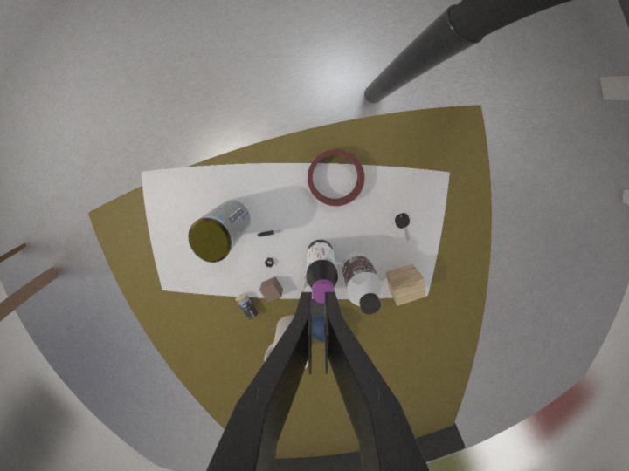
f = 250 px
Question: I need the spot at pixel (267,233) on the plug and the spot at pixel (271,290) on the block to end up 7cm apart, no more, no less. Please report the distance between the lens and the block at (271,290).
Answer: 45cm.

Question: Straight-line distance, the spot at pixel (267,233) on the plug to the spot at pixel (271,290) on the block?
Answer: 11cm.

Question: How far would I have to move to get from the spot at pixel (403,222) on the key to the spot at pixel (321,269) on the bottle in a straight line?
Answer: 19cm.

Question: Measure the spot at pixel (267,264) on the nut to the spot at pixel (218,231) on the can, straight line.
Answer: 16cm.

